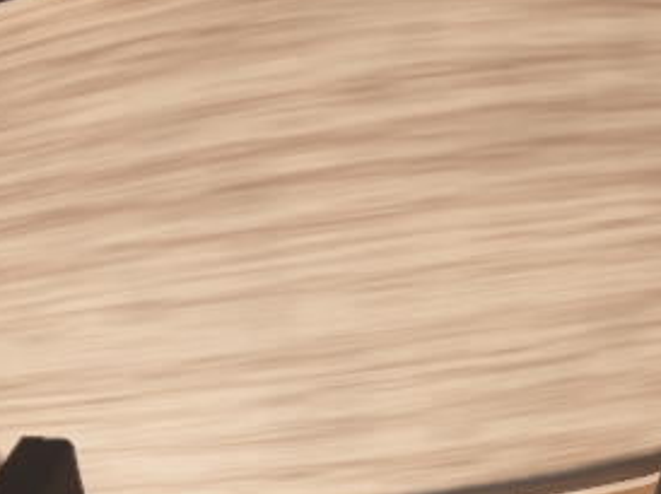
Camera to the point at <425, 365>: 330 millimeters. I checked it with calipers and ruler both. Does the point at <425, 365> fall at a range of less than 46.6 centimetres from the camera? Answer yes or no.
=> yes
